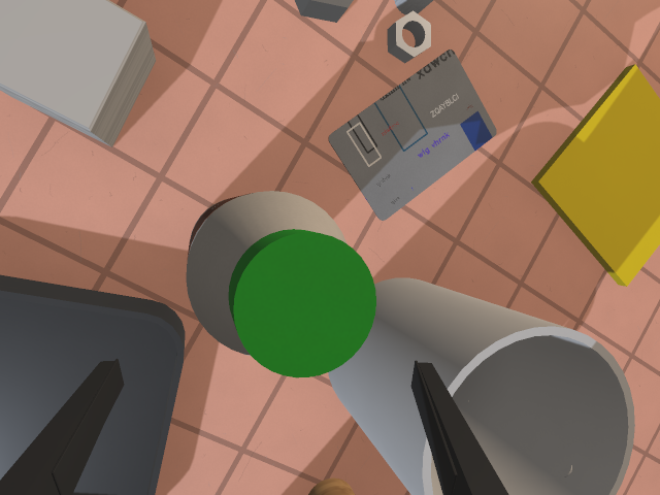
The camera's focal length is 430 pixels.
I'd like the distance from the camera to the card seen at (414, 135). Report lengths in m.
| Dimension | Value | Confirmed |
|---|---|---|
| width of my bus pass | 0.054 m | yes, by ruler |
The camera is separated from the card seen at (414, 135) by 0.235 m.

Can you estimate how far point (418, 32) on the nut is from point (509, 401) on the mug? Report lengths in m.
A string stretched from point (509, 401) on the mug to point (418, 32) on the nut would measure 0.19 m.

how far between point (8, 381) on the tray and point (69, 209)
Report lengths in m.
The direct distance between point (8, 381) on the tray and point (69, 209) works out to 0.081 m.

